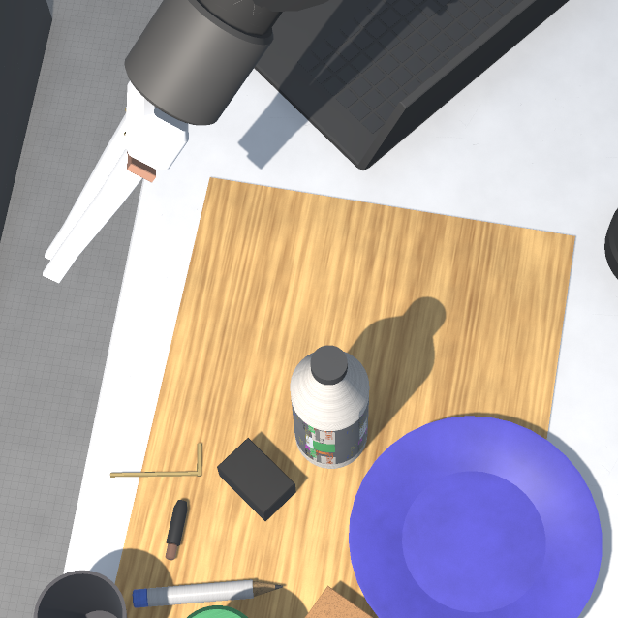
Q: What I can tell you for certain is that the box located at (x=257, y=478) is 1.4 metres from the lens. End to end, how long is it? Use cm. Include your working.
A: Distance from the camera = 140.0 cm (from the question)
Opposite edges: (231, 453), (282, 505)
Size in the image = √((282 - 231)² + (505 - 453)²) = 73 px
Focal length ≈ 1590 px
Real size = distance from the camera · size in the image / focal length = 140.0 · 73 / 1590 = 6.4 cm
